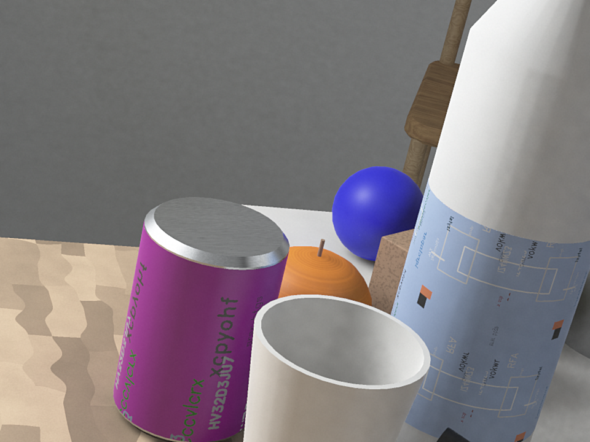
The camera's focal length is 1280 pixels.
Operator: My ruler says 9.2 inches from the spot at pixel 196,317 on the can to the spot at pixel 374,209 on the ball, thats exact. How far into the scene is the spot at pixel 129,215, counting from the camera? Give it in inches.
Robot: around 85.9 inches
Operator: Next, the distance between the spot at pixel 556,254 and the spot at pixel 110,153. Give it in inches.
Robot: around 77.2 inches
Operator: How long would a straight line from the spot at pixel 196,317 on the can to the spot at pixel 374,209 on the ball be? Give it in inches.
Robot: 9.2 inches
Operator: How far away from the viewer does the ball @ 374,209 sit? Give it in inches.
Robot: around 29.2 inches
